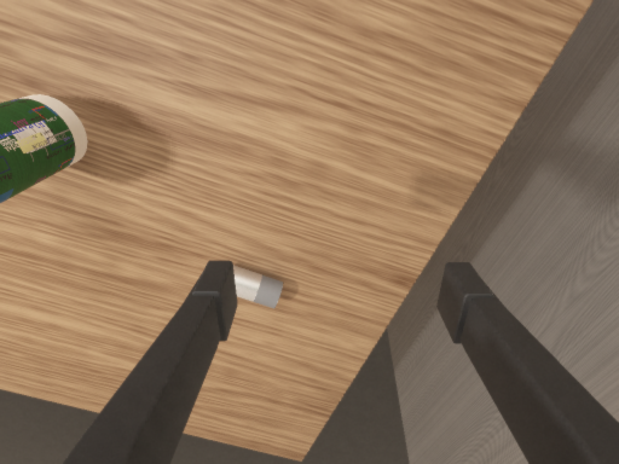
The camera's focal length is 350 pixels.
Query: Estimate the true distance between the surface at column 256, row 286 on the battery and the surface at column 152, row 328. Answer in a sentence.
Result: The straight-line distance between the surface at column 256, row 286 on the battery and the surface at column 152, row 328 is 15.2 cm.
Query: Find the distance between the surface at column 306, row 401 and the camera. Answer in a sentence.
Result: The depth of the surface at column 306, row 401 is 43.3 cm.
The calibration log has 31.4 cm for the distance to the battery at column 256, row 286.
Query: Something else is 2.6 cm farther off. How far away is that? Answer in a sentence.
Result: It works out to 34 cm.
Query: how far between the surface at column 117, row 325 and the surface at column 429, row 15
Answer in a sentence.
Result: The surface at column 117, row 325 and the surface at column 429, row 15 are 40.6 cm apart.
